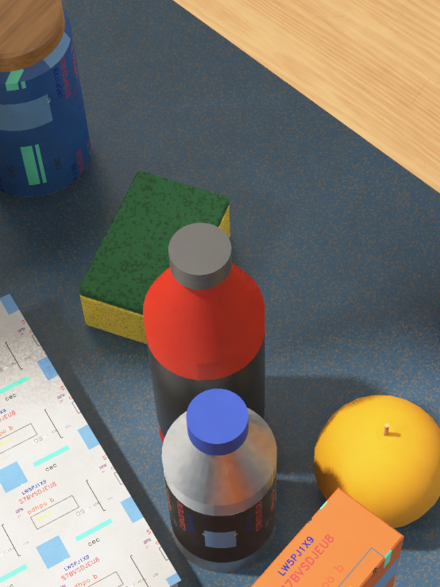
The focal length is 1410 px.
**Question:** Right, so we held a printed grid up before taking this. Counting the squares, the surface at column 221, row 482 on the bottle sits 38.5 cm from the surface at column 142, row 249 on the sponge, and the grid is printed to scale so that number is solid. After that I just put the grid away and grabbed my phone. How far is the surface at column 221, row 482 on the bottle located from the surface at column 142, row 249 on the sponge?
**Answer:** 38.5 cm.

